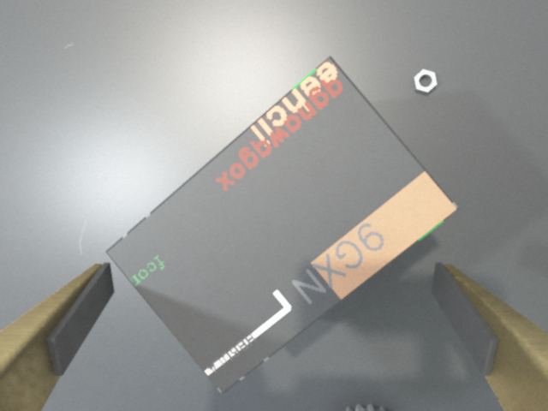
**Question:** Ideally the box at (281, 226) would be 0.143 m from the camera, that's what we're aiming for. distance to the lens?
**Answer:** About 0.131 m.

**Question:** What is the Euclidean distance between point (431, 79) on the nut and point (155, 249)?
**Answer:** About 0.156 m.

